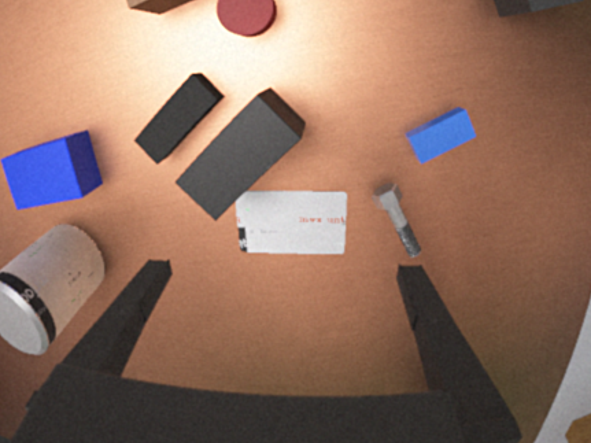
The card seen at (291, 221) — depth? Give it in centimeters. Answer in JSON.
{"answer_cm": 28}
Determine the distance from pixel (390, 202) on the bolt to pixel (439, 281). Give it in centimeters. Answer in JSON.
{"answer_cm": 10}
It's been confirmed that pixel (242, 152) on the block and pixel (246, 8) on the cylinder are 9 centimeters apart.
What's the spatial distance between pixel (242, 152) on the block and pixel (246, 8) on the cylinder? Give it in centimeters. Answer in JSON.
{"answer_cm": 9}
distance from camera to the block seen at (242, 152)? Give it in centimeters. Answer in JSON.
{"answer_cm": 20}
